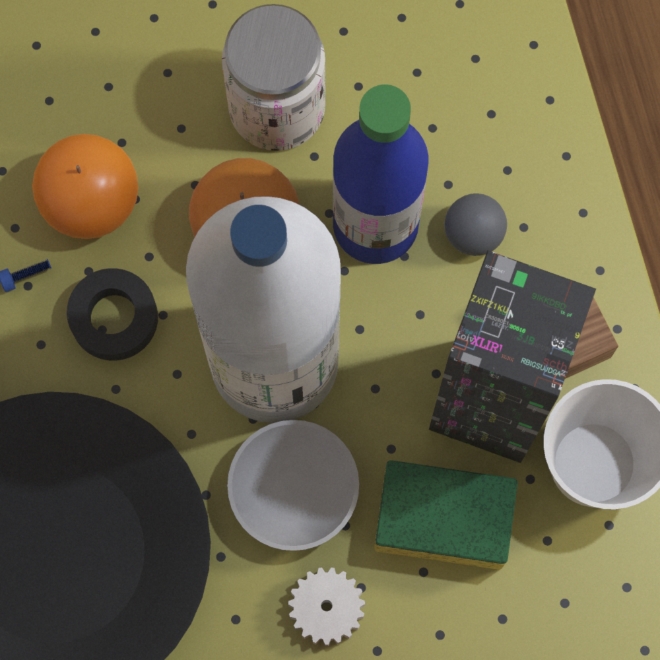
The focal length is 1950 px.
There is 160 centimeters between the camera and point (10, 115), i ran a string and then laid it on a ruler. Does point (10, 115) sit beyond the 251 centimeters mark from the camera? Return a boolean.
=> False
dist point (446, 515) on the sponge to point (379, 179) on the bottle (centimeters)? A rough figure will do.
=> Straight line: 27 centimeters.
